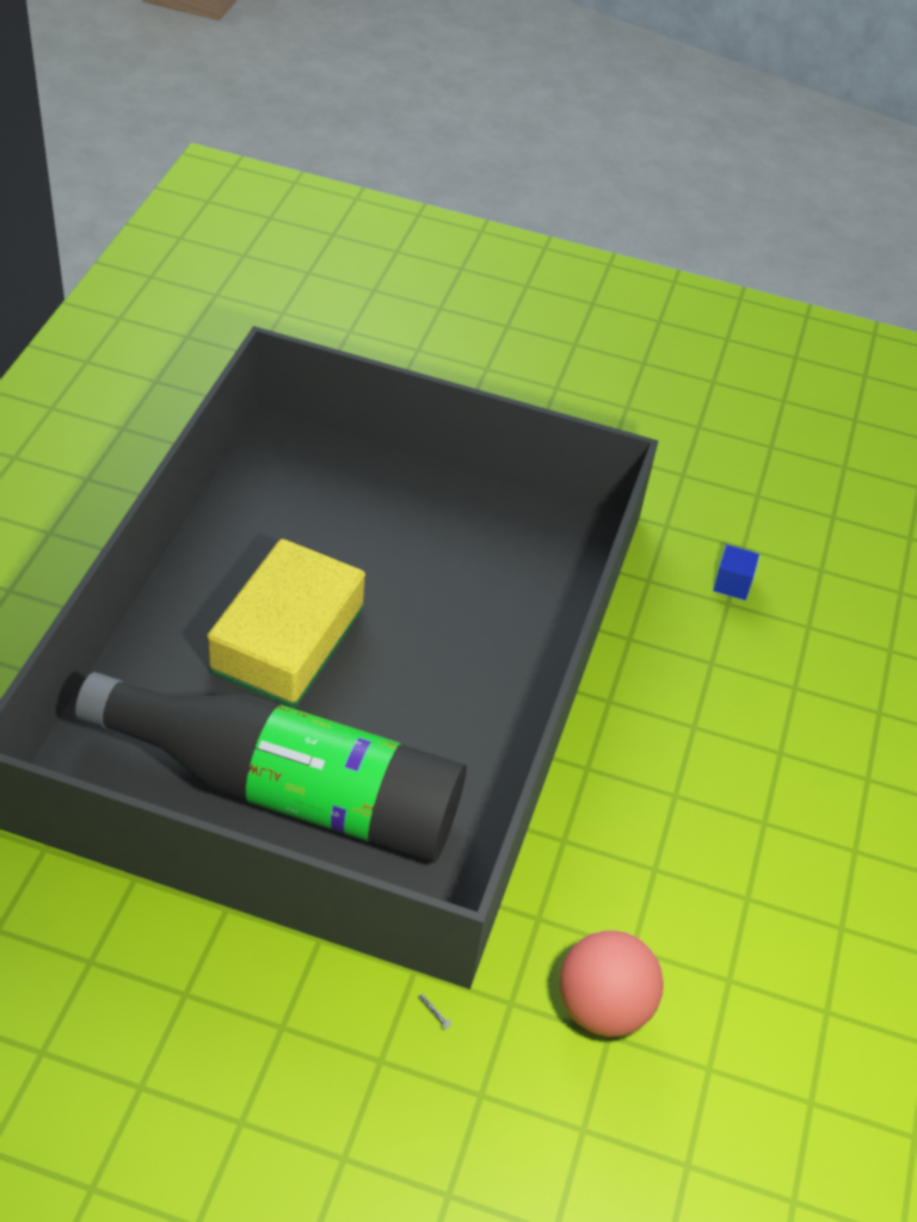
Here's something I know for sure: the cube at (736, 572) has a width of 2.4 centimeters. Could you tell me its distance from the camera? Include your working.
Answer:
True size: about 2.4 cm (given)
Opposite edges: (719, 567), (753, 577)
Apparent size = sqrt((753 - 719)^2 + (577 - 567)^2) = 35 px
Focal length: about 1580 px
Distance from the camera = focal length * true size / apparent size = 1580 * 2.4 / 35 = 108.3 cm
